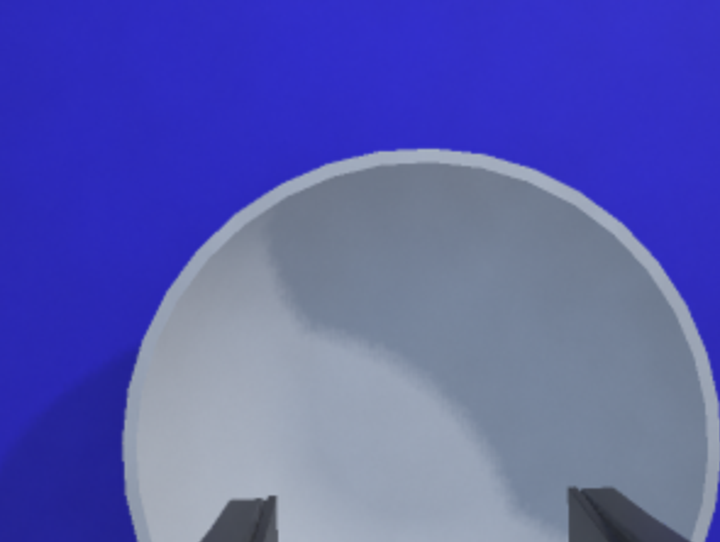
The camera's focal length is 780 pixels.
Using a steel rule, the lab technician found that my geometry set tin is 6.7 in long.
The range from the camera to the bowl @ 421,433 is 8.2 in.
